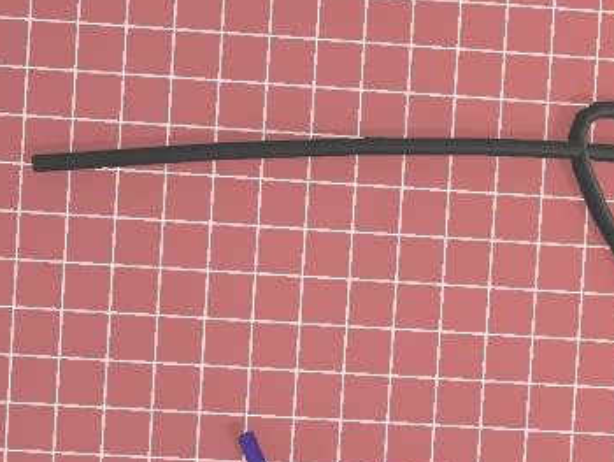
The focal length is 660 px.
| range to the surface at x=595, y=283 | 10 inches. |
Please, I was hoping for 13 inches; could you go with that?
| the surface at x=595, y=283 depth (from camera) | 10 inches. |
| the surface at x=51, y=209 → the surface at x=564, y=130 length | 8 inches. |
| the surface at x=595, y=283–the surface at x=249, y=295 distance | 5 inches. |
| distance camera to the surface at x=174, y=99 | 10 inches. |
